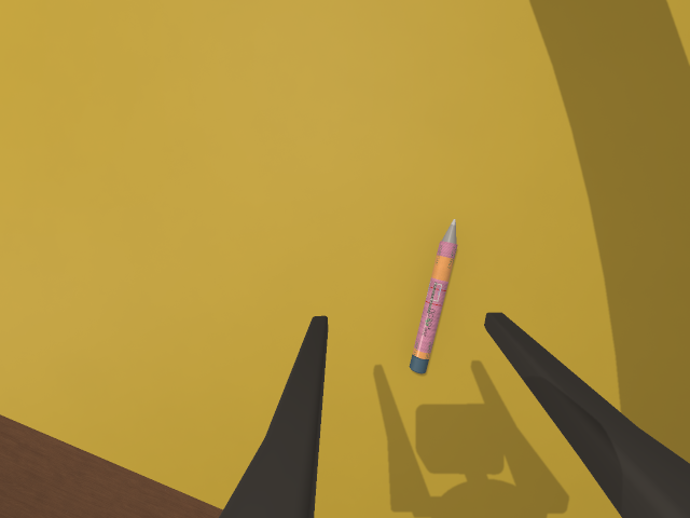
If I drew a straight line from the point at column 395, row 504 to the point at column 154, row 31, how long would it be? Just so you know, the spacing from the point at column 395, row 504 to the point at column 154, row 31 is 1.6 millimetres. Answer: That 1.6 millimetres doesn't fit this picture. I'd estimate 436 millimetres.
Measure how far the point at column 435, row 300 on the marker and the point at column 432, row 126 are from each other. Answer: Approx. 130 millimetres
